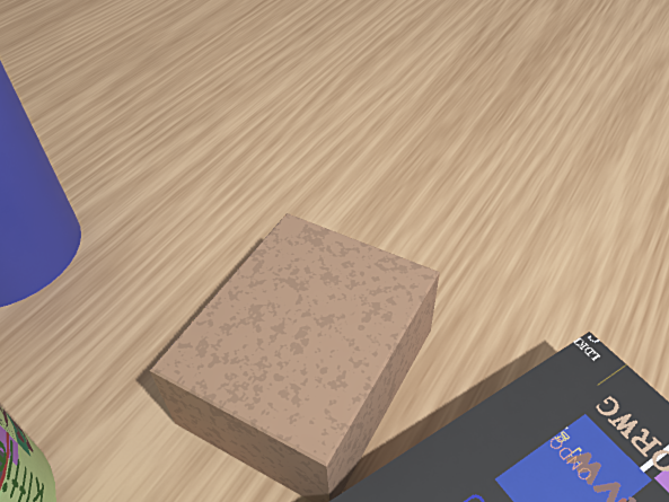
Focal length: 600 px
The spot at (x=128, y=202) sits 307 millimetres from the camera.
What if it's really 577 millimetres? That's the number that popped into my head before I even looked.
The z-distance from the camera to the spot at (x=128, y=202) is 307 millimetres.
